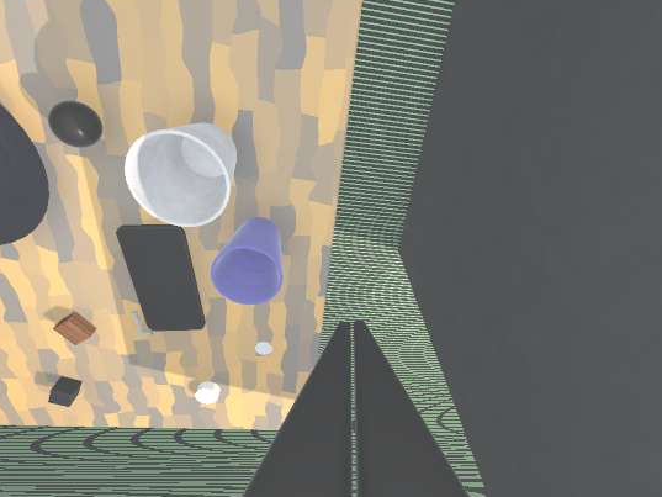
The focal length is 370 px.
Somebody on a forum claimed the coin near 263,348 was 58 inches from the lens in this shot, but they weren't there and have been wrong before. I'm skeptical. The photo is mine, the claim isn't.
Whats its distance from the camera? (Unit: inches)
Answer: approx. 21.7 inches
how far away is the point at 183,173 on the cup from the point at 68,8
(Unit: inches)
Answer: approx. 6.4 inches
